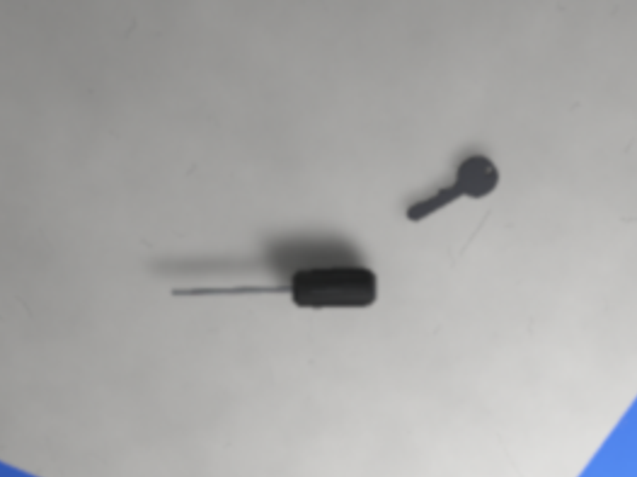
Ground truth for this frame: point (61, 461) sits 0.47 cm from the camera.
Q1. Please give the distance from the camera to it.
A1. I think there's been a mix-up: it looks like 0.474 meters, not 0.47 cm.

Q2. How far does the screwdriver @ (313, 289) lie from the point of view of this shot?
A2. 0.422 meters

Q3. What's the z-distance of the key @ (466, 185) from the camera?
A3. 0.424 meters

